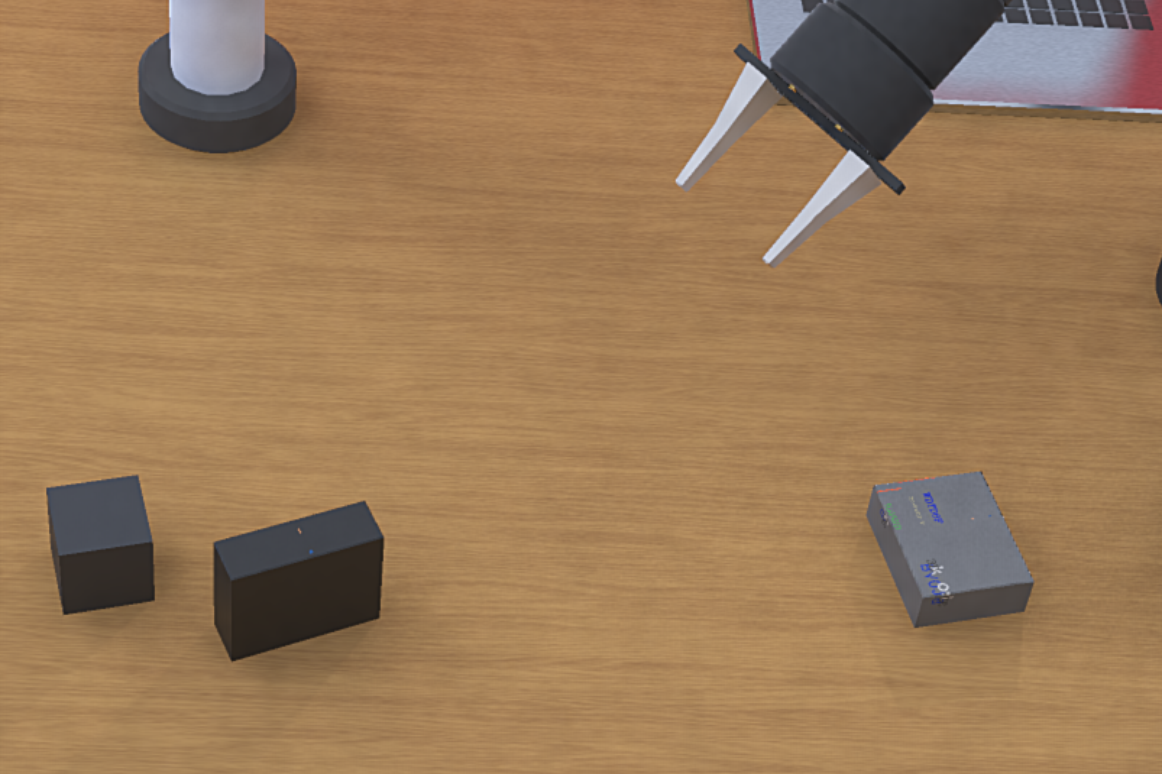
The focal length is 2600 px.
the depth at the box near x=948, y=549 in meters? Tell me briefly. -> It's 1.5 m away.
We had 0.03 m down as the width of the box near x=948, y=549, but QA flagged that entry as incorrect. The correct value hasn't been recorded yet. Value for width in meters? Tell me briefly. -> 0.08 m or so.
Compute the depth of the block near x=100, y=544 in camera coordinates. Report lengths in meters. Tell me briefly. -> Depth: 1.4 m.
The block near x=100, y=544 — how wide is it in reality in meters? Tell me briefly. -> Somewhere near 0.05 m.
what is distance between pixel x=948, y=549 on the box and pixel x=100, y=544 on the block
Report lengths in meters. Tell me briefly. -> Just about 0.48 m.
